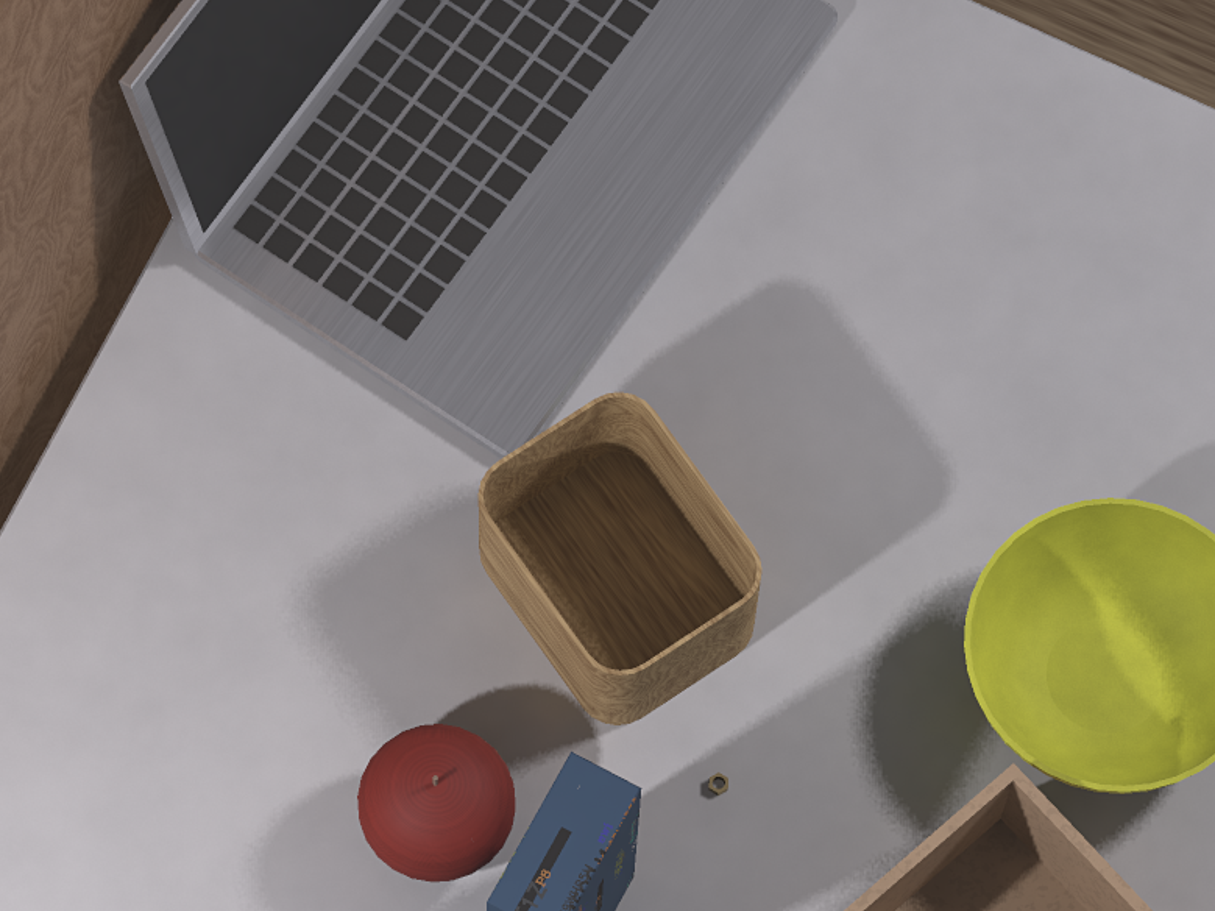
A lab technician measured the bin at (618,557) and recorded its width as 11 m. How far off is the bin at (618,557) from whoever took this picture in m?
Around 2.8 m.
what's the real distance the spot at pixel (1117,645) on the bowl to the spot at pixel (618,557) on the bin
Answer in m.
It's about 0.26 m.
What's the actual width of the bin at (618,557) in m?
11 m can't be right. It looks like about 0.12 m.
